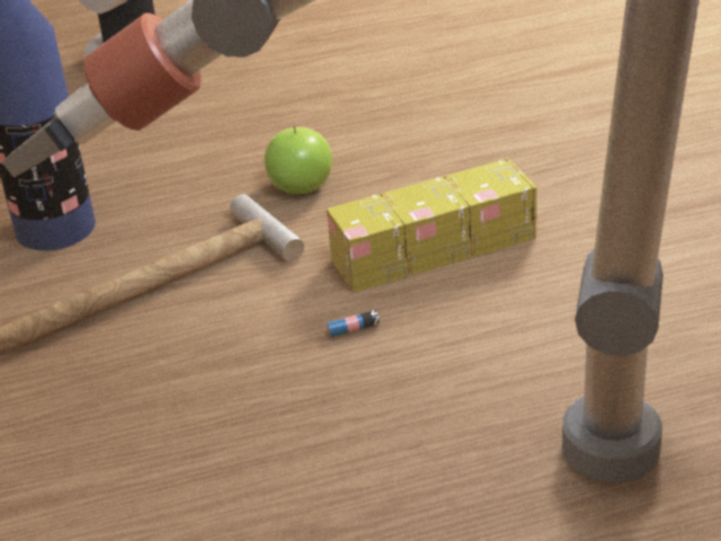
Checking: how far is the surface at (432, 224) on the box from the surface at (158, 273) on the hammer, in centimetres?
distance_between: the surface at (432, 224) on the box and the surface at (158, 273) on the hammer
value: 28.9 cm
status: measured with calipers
28.9cm
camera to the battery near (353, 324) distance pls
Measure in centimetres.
134.3cm
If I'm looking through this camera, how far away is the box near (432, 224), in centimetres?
139.4cm
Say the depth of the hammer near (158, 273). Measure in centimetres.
141.8cm
